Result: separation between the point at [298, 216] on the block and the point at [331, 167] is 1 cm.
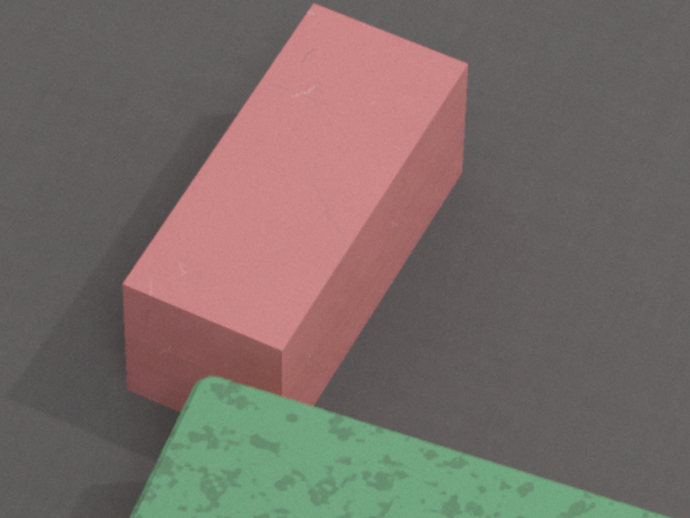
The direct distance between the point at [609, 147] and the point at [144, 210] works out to 7 cm.
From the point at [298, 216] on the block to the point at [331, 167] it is 1 cm.
